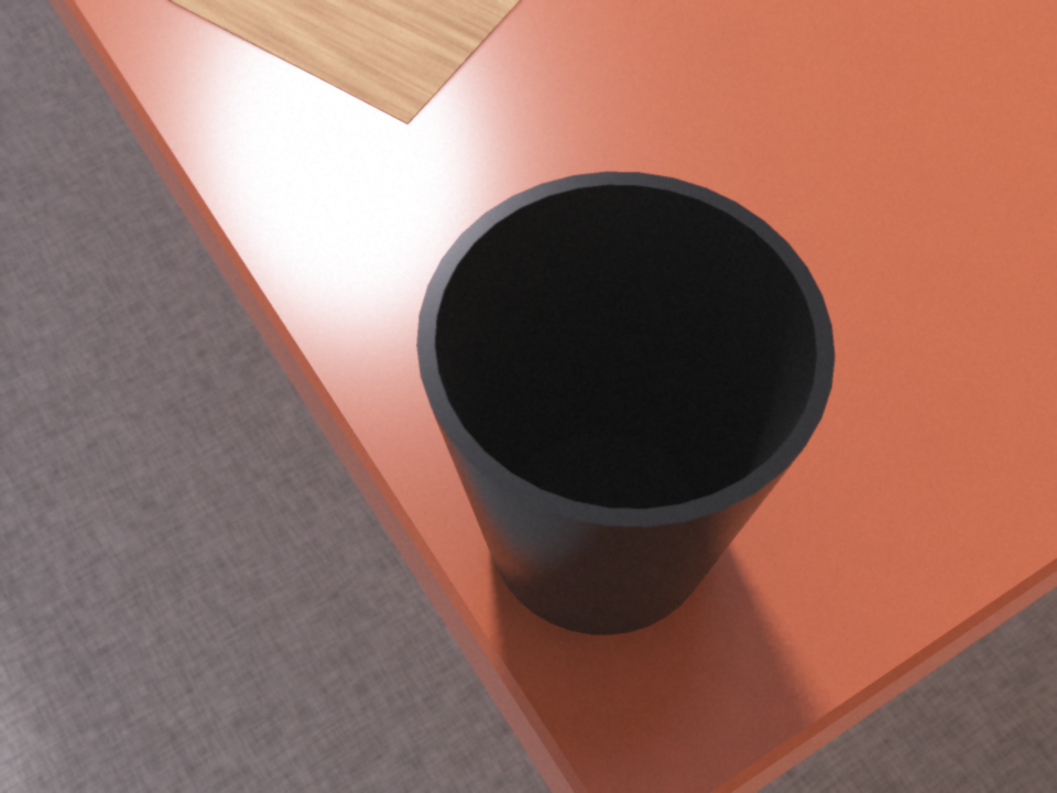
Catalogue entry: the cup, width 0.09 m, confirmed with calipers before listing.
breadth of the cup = 0.09 m.
